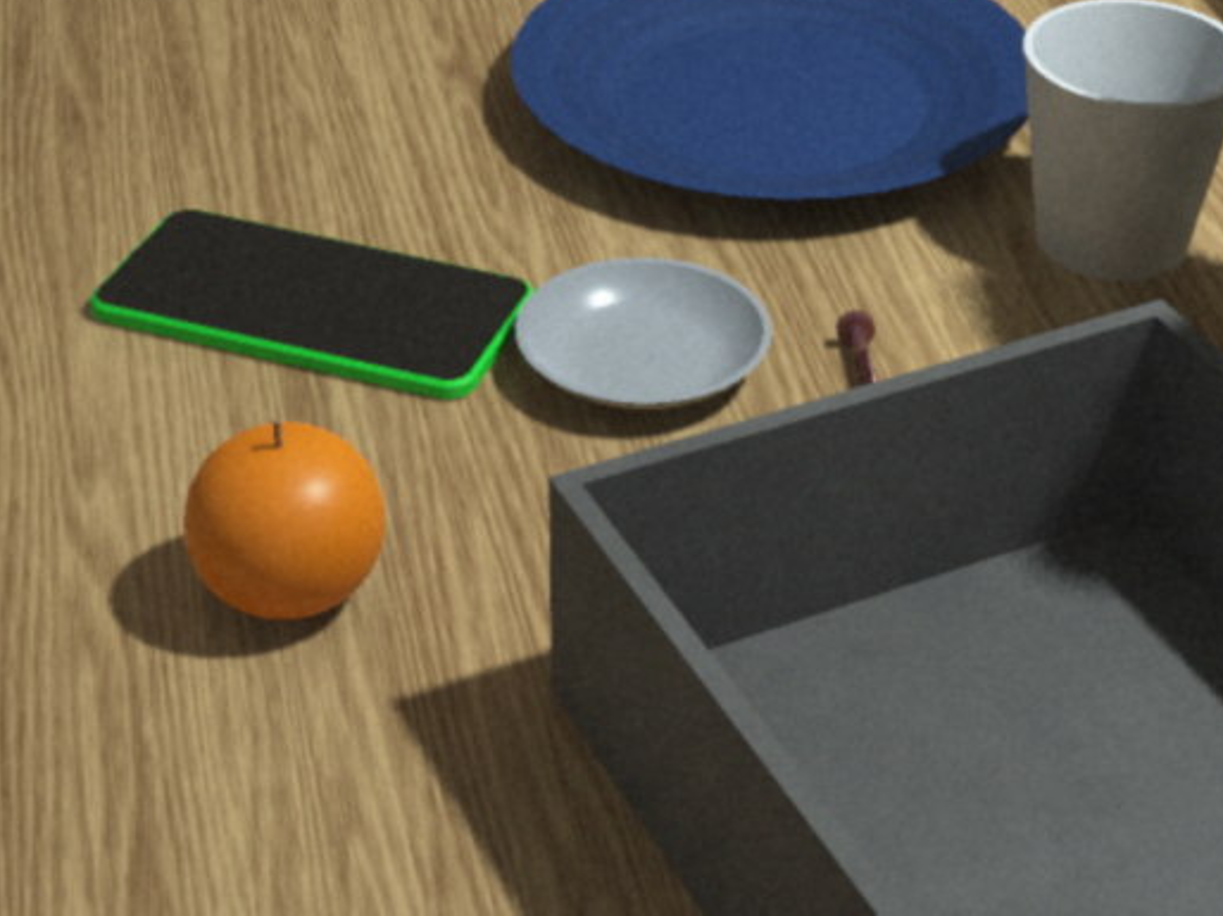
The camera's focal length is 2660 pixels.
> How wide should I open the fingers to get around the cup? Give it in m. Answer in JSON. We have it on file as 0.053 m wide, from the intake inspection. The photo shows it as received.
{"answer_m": 0.053}
